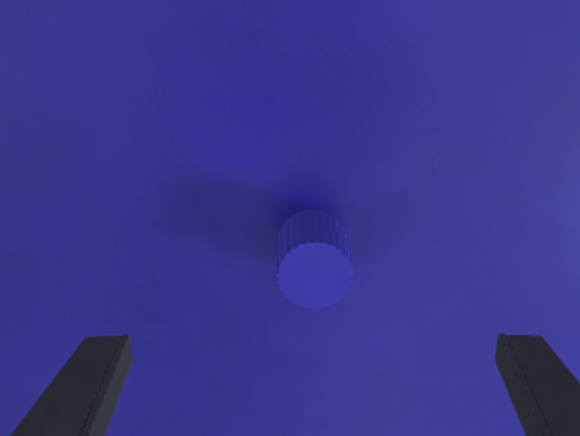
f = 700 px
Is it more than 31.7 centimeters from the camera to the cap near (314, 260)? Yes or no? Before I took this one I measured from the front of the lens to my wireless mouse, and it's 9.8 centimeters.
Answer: no
